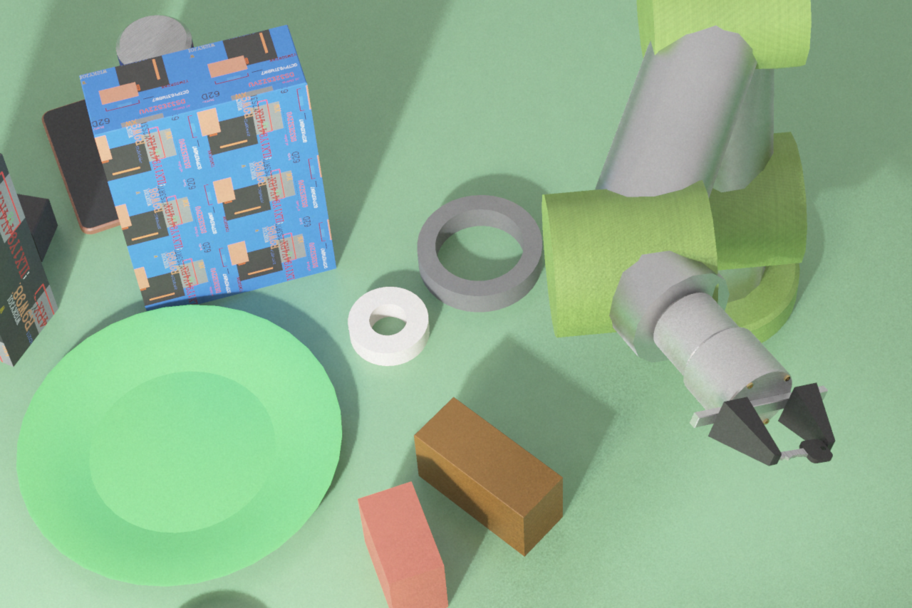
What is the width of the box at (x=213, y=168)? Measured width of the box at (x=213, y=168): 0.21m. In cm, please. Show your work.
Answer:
True size = 21.0 cm (your figure)
No estimate is needed, so the answer is 21.0 cm.
